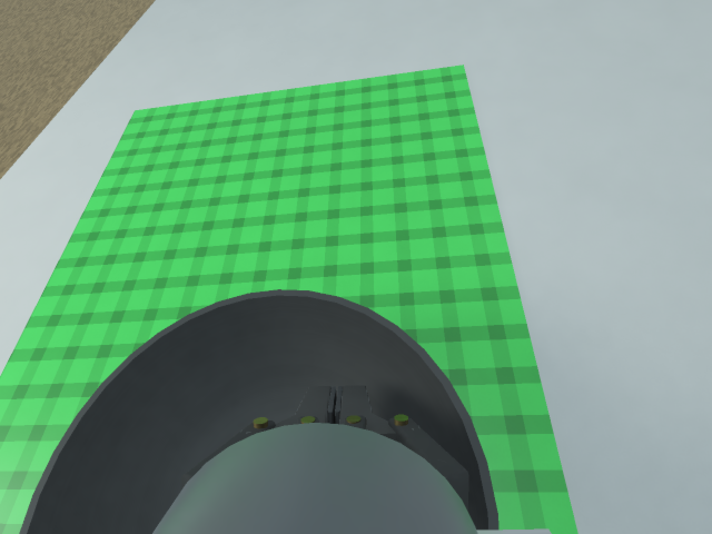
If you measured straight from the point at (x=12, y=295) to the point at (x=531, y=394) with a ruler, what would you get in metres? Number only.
0.317

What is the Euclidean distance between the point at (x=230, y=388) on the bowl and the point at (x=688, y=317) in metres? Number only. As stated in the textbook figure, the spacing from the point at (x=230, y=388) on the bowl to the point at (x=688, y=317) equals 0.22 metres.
0.22

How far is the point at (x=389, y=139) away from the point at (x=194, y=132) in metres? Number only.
0.166

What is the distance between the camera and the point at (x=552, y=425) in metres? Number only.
0.169

